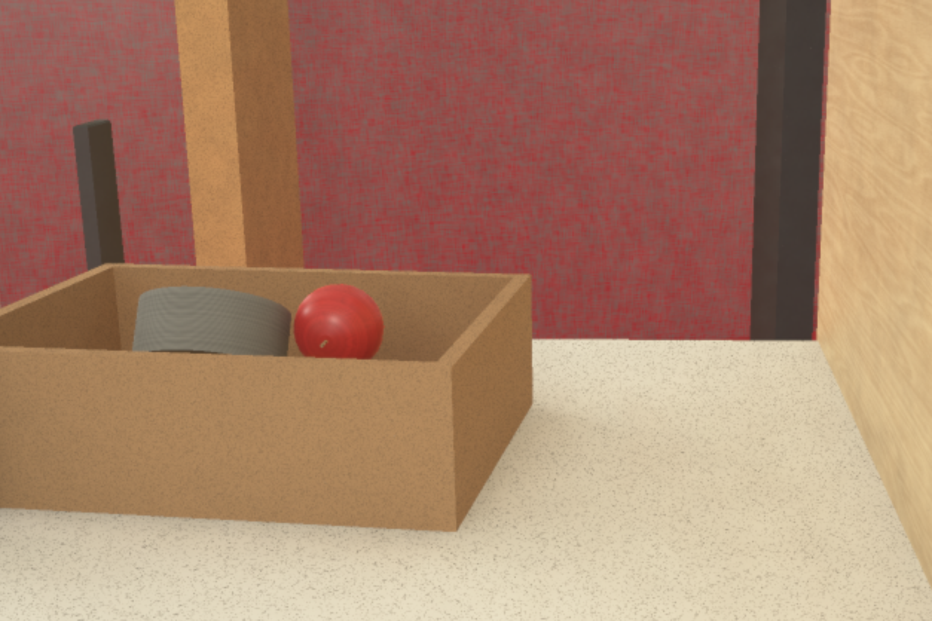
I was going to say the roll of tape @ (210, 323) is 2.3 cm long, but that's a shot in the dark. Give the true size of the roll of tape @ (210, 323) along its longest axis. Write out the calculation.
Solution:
Depth ≈ 102.4 cm
Opposite edges: (136, 318), (289, 323)
Size in the image = √((289 - 136)² + (323 - 318)²) = 153 px
Focal length ≈ 1370 px
Real size = depth × size in the image / focal length = 102.4 × 153 / 1370 = 11.4 cm
